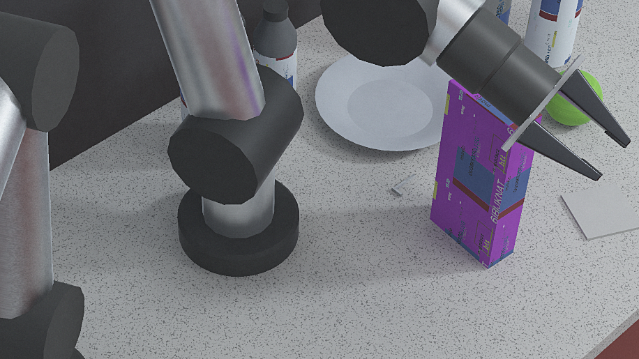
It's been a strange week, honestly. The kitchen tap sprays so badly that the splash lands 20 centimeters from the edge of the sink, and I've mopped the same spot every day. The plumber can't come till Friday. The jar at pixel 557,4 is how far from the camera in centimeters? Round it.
~157 centimeters.
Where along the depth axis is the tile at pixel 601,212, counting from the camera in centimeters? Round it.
~148 centimeters.
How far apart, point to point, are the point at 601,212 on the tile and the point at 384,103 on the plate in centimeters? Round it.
~30 centimeters.
